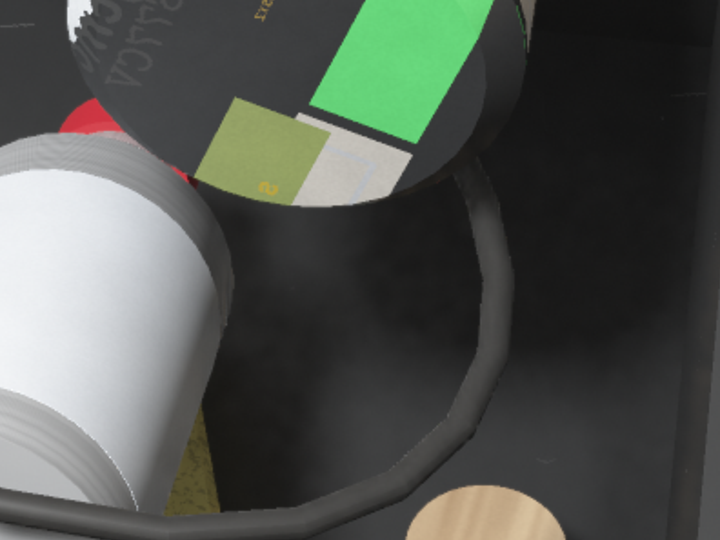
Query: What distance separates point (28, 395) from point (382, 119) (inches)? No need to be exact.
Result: 3 inches.
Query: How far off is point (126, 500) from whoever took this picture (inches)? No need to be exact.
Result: 25 inches.
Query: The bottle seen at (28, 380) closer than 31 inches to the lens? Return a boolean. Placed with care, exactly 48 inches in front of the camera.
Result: False
